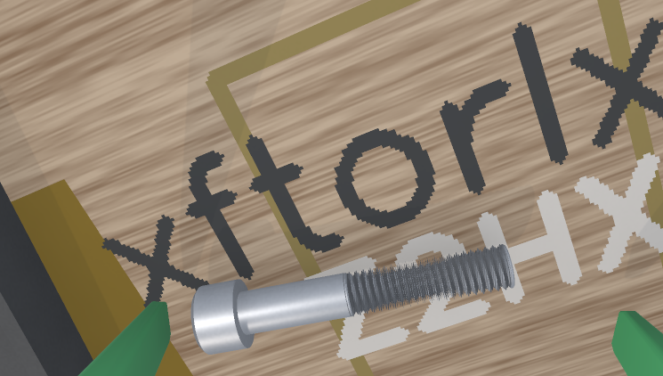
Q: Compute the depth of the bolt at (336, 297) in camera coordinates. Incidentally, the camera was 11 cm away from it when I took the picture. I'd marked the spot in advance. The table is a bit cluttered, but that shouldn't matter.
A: 11 cm
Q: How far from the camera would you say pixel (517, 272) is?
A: 11.9 cm
